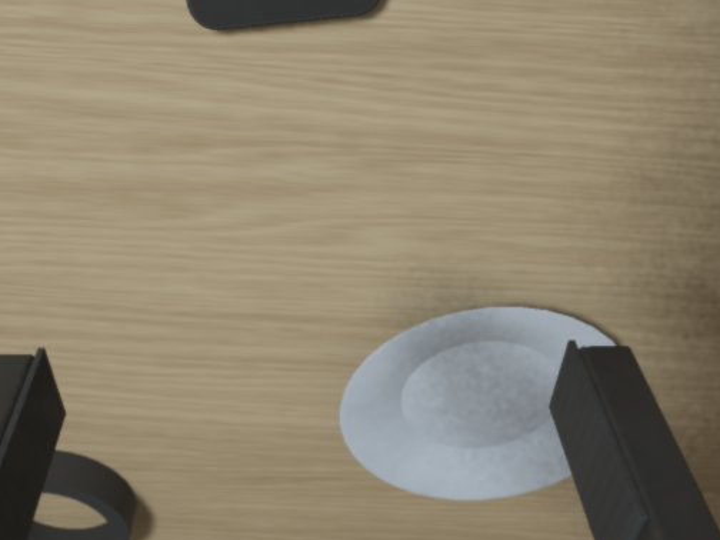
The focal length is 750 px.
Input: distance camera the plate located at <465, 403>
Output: Roughly 16.5 in
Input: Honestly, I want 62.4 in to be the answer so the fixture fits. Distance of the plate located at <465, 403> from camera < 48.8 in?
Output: Yes
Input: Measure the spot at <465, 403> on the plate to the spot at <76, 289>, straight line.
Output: Roughly 8.5 in
